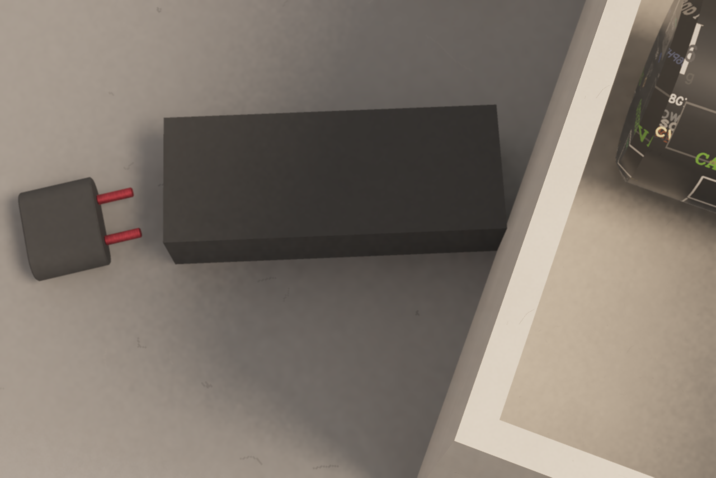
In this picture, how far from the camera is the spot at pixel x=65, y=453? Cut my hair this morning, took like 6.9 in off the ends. around 18.4 in
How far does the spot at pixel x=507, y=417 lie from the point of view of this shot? around 18.5 in
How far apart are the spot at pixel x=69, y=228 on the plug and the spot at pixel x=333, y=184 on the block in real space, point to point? around 4.5 in
